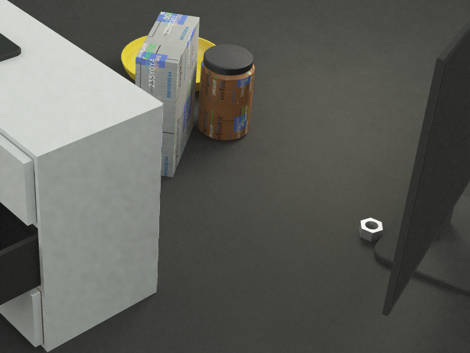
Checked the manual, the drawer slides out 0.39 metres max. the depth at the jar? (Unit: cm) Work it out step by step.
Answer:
Actual size: about 8.7 cm
Endpoints: (199, 91), (252, 94)
Size in pixels = sqrt((252 - 199)^2 + (94 - 91)^2) = 53 px
Focal length: about 1000 px
Distance = focal length * actual size / size in pixels = 1000 * 8.7 / 53 = 164.2 cm
